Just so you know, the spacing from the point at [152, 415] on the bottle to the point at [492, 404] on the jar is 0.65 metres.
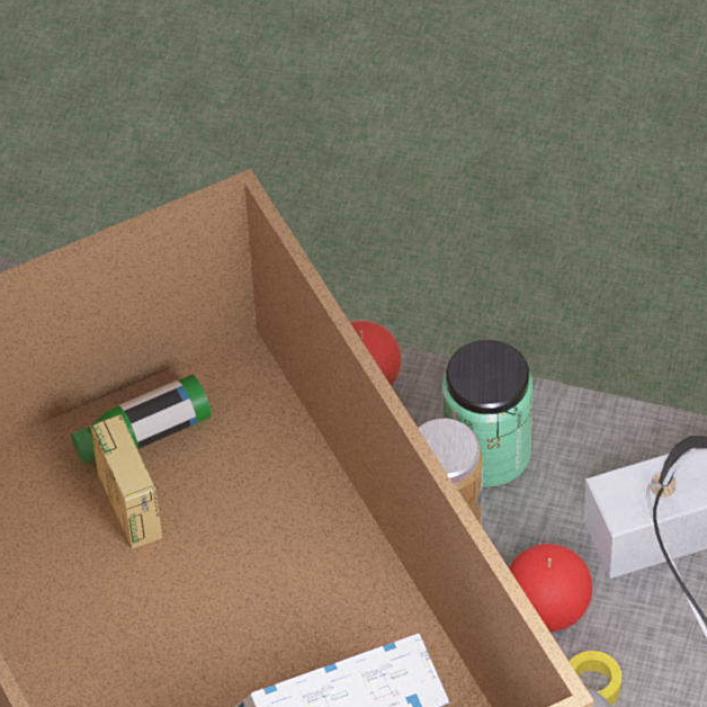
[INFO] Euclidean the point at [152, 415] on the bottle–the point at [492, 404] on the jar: 0.65 metres
